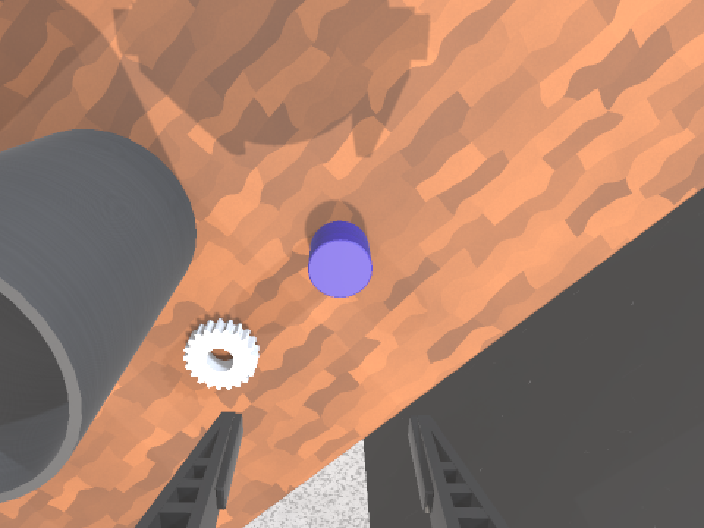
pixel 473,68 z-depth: 194 millimeters
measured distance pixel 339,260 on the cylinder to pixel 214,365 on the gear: 88 millimeters
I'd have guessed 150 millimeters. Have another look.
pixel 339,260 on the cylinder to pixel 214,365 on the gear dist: 88 millimeters
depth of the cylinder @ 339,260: 200 millimeters
